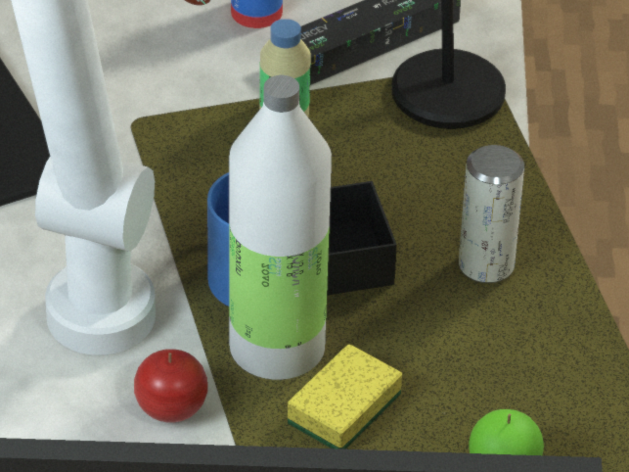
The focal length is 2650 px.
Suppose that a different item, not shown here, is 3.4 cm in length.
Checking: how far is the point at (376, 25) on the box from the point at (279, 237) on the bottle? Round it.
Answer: Approximately 50 cm.
